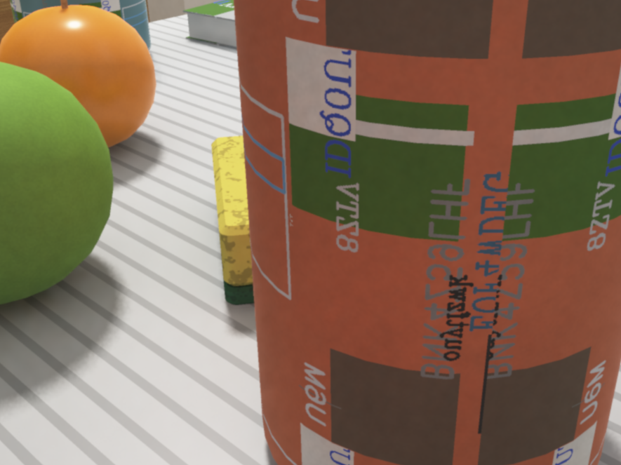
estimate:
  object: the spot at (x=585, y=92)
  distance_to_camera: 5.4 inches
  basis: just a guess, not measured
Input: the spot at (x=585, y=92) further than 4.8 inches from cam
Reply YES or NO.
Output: NO
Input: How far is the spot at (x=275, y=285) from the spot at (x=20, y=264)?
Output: 3.8 inches
